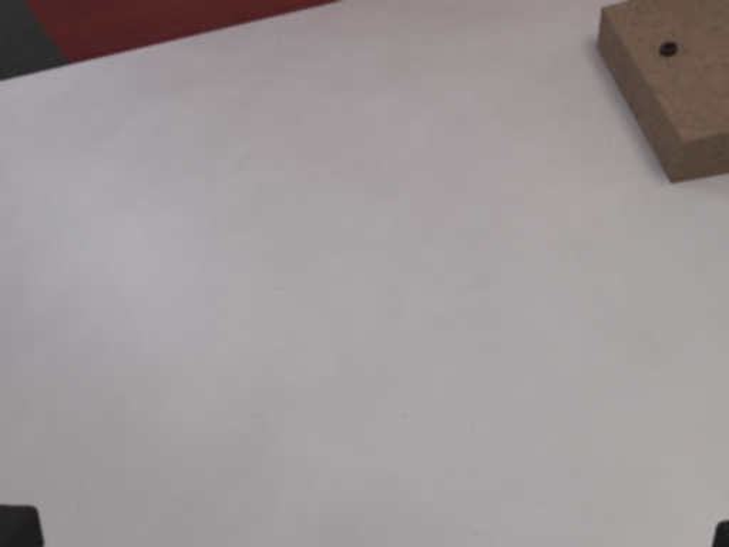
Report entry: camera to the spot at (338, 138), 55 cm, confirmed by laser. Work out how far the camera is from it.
55 cm
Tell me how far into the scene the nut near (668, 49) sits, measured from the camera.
44.1 cm
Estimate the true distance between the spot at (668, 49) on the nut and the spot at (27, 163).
68.5 cm
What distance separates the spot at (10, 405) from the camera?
44.2 cm
